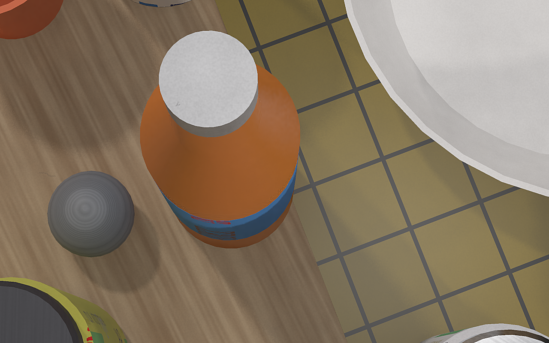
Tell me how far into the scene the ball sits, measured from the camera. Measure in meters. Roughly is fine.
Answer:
0.58 m
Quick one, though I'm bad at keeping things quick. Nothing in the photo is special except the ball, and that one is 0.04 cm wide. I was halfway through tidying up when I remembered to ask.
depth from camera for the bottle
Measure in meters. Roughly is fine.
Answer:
0.42 m
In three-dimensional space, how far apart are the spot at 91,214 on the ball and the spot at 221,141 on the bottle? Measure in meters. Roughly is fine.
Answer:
0.18 m
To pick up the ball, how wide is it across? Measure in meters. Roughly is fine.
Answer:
That 0.04 cm doesn't fit this picture. I'd estimate 0.04 m.
